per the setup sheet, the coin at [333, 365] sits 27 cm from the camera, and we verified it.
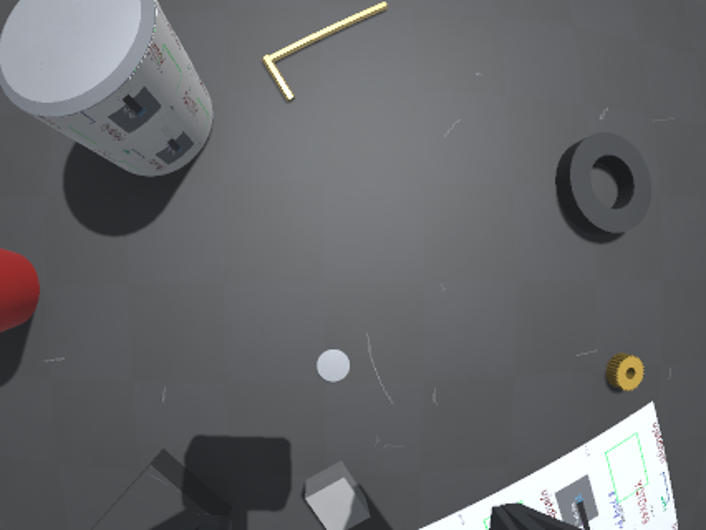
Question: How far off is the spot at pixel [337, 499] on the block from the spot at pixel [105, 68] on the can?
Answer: 22.2 cm

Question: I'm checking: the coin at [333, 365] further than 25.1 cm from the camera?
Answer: Yes

